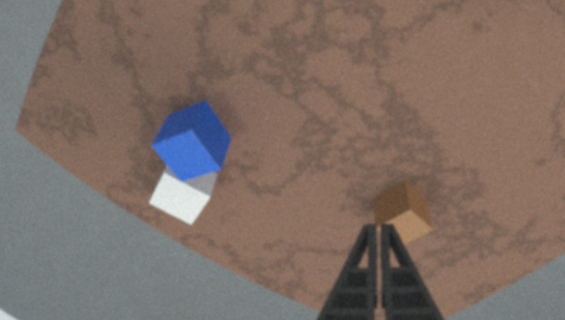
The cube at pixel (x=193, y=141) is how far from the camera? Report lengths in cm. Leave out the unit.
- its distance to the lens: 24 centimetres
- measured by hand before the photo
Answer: 24
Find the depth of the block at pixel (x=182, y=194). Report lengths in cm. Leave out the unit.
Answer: 28.7
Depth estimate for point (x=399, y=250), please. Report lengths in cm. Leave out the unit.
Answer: 11.6
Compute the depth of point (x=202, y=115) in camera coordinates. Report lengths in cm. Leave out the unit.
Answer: 24.9
